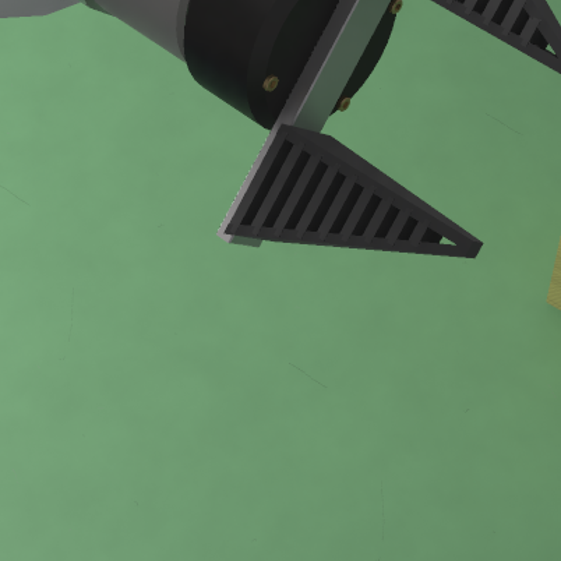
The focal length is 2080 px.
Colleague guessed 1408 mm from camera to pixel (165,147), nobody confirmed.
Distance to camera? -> 1954 mm
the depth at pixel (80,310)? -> 1861 mm
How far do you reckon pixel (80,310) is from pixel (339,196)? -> 1278 mm
